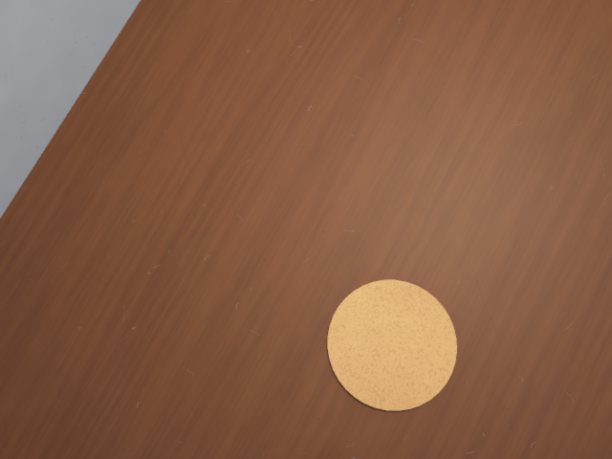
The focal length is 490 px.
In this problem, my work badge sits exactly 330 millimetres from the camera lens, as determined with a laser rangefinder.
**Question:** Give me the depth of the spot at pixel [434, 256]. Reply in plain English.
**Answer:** Somewhere near 410 millimetres.

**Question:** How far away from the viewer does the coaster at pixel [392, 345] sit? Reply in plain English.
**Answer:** 396 millimetres, roughly.

